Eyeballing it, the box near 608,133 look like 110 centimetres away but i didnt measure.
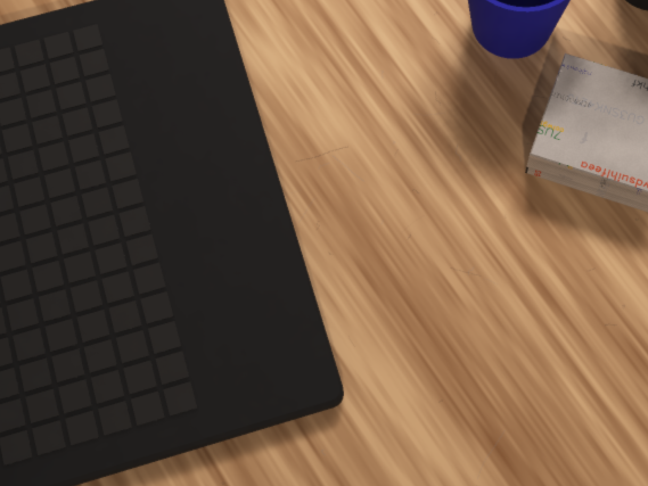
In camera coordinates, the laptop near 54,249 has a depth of 79.3 centimetres.
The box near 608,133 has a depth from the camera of 79.1 centimetres.
